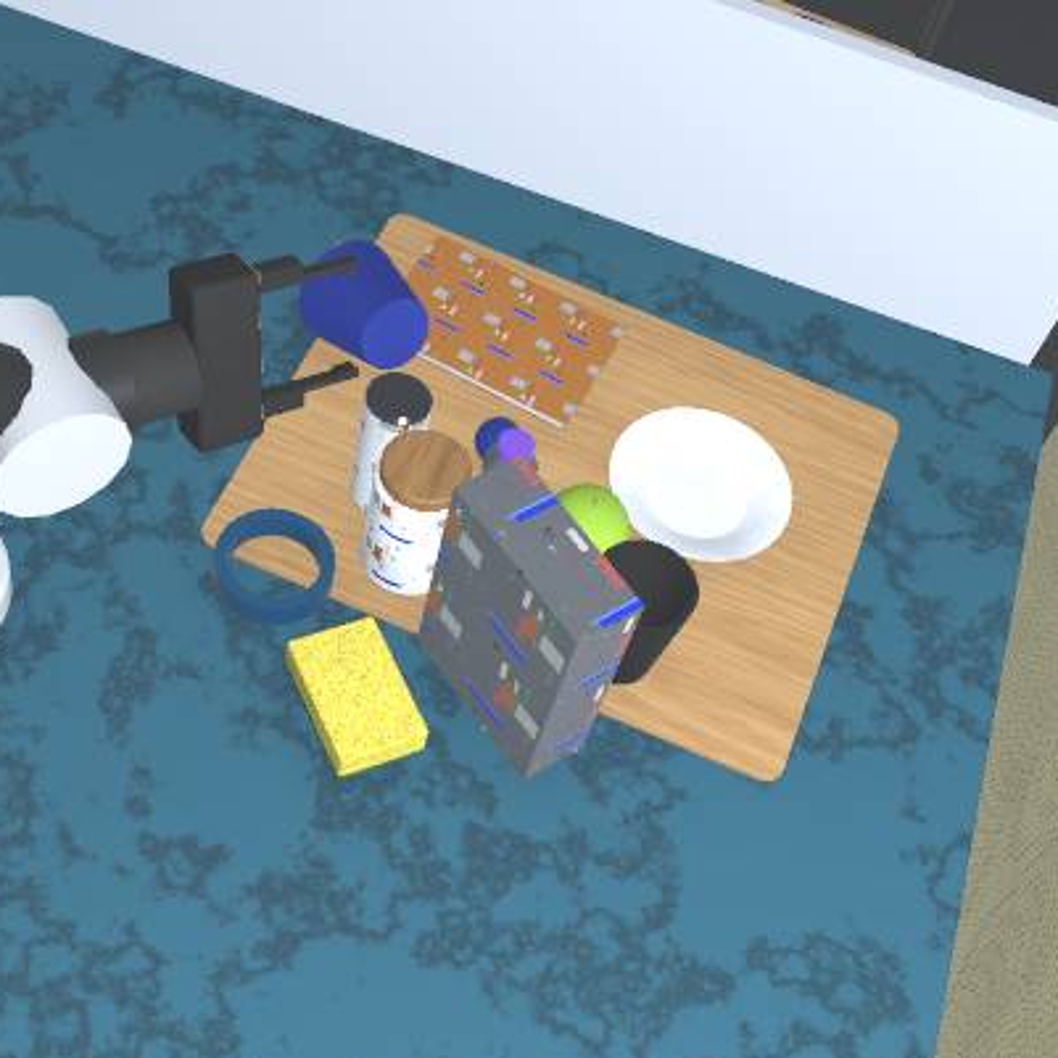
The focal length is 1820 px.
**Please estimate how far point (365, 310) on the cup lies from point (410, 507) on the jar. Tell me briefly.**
Close to 0.16 m.

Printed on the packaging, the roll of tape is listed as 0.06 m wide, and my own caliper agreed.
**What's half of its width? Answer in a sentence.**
That would be 0.03 m.

